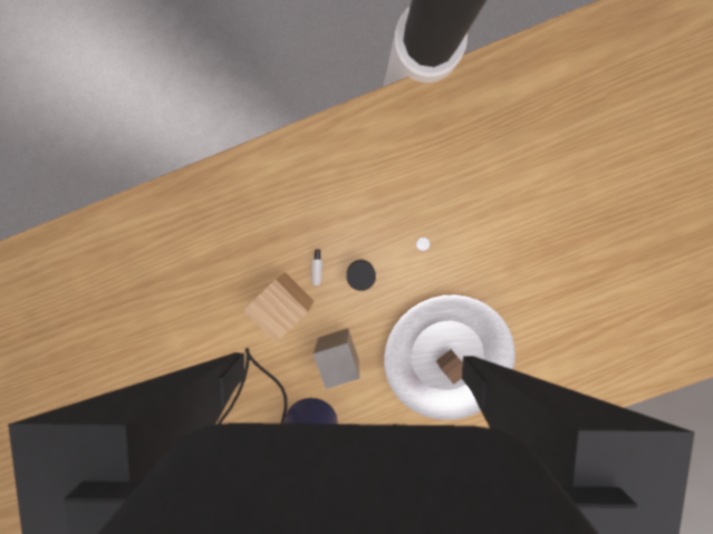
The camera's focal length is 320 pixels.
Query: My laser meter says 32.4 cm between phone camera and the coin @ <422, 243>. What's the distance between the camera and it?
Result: 32.4 cm
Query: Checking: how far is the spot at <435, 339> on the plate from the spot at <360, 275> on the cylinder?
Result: 10.7 cm
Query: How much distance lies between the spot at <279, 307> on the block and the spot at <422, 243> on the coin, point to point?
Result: 15.3 cm
